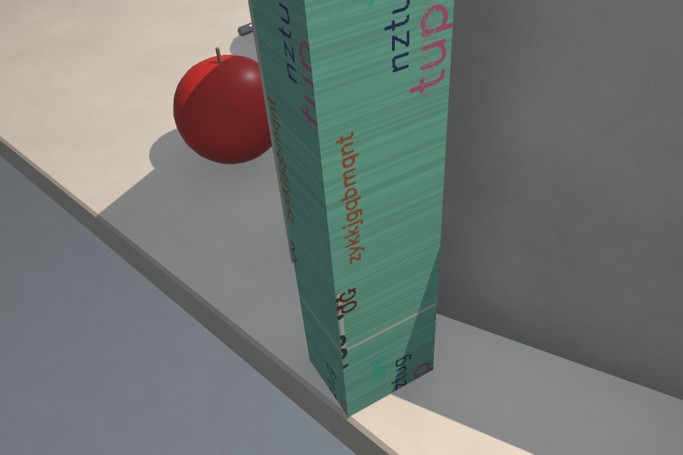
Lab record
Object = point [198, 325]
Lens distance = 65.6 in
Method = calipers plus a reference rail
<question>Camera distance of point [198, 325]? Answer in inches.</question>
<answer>65.6</answer>
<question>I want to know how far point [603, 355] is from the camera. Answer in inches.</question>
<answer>13.1</answer>
